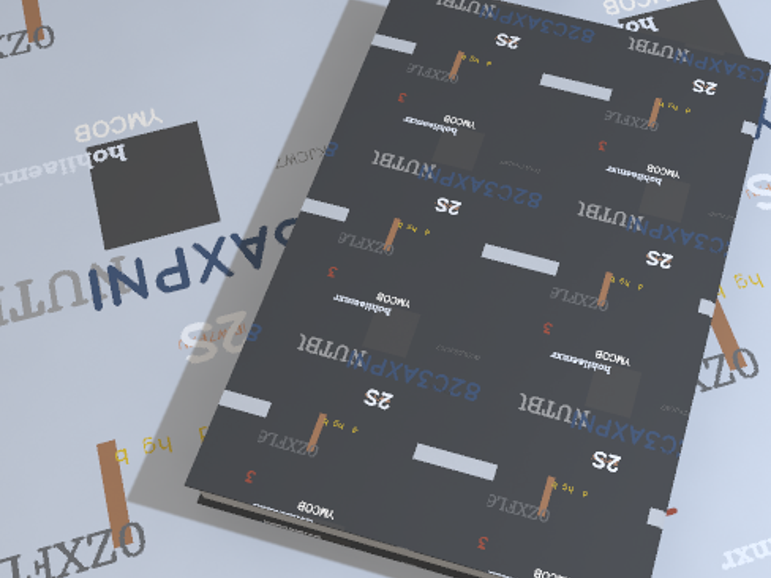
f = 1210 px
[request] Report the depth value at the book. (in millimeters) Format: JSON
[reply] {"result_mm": 371}
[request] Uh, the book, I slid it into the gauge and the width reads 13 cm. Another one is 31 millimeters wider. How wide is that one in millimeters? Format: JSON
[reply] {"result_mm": 161}
